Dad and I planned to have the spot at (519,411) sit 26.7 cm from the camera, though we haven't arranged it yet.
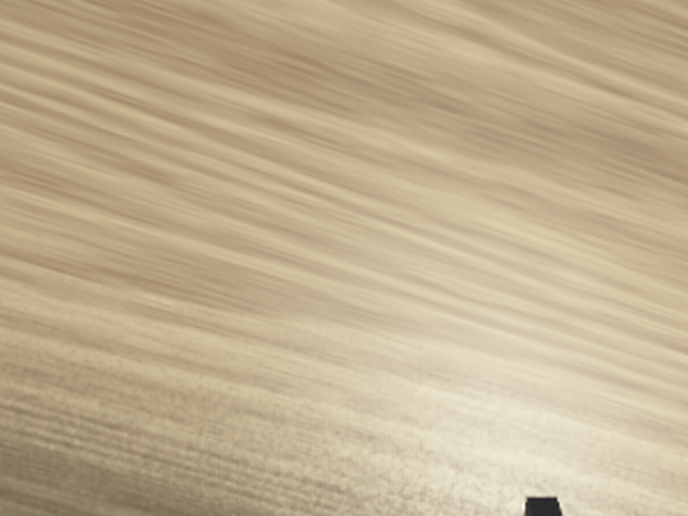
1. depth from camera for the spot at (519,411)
In camera coordinates, the spot at (519,411) has a depth of 34.5 cm.
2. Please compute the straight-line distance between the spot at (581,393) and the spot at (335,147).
From the spot at (581,393) to the spot at (335,147) it is 10.4 cm.
